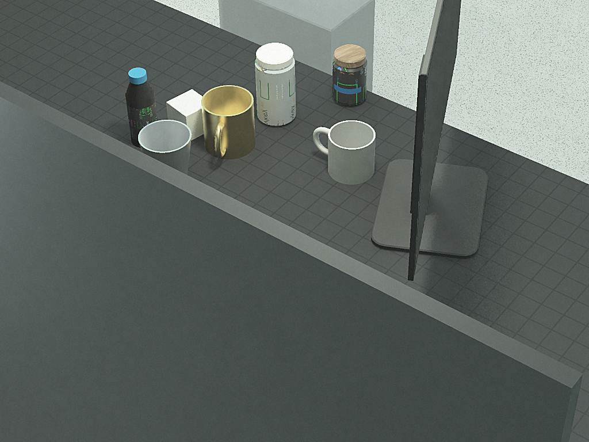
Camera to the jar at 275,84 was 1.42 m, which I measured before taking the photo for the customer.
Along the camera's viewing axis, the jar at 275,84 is 1.42 m out.
